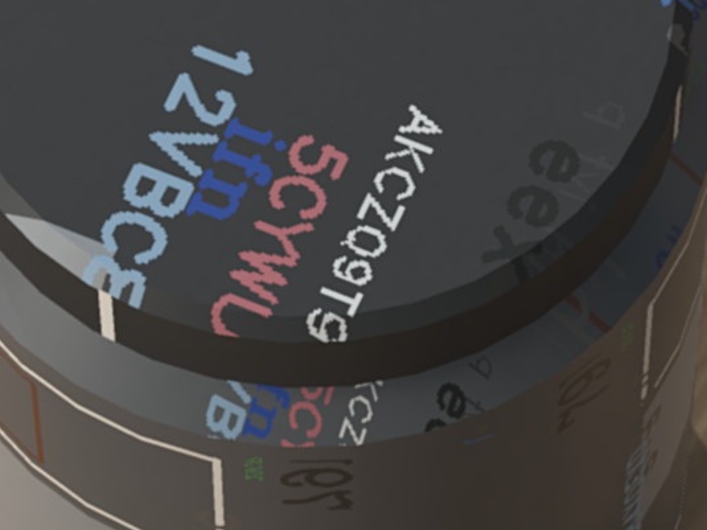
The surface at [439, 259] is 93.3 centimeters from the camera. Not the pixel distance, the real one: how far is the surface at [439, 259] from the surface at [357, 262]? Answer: Around 1.1 centimeters
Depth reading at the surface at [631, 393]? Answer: Around 98.4 centimeters
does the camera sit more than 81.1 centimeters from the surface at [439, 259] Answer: Yes
